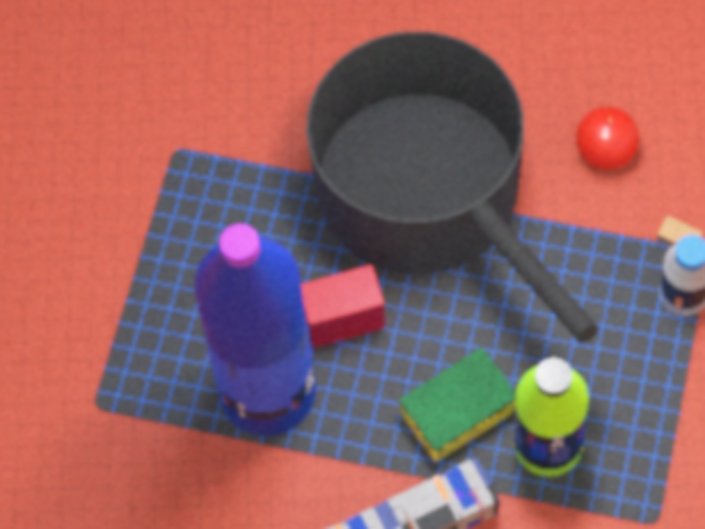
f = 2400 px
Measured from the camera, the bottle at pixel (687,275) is 2.15 m away.
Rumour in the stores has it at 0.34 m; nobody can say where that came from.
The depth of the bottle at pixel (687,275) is 2.15 m.
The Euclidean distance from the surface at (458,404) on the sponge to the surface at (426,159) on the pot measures 0.27 m.
